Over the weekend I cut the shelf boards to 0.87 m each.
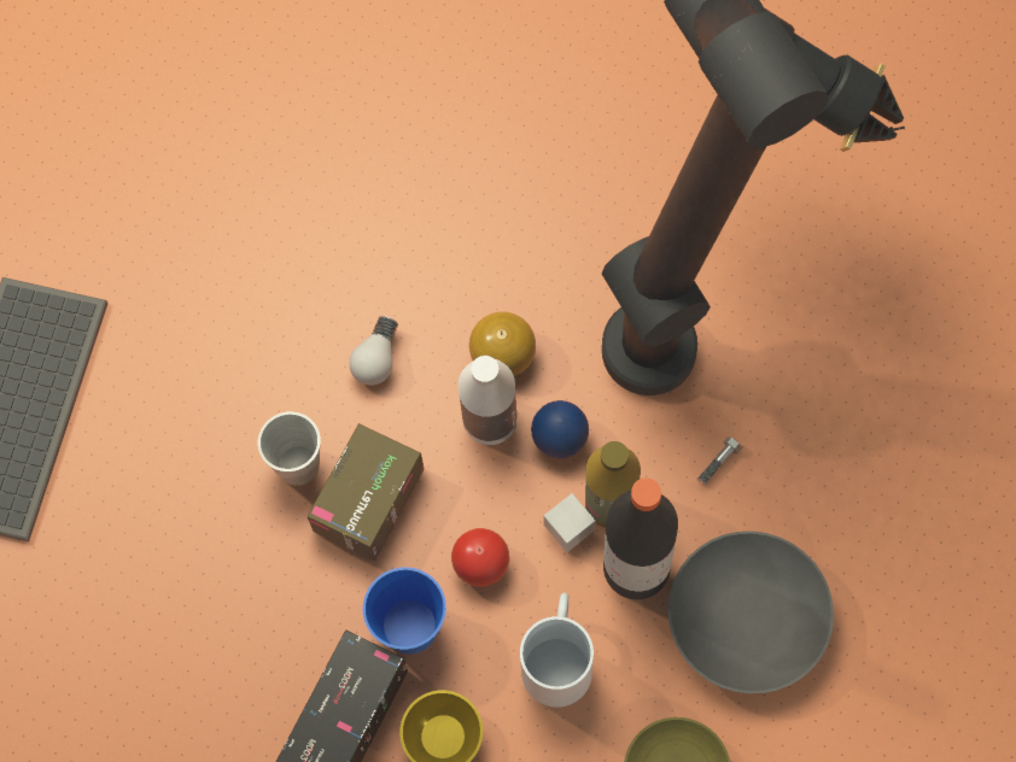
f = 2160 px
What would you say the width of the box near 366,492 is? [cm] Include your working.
Distance from the camera ≈ 242.7 cm
Opposite edges: (331, 473), (400, 510)
Span in the image = √((400 - 331)² + (510 - 473)²) = 78 px
True span = distance from the camera · span in the image / focal length = 242.7 · 78 / 2160 = 8.8 cm
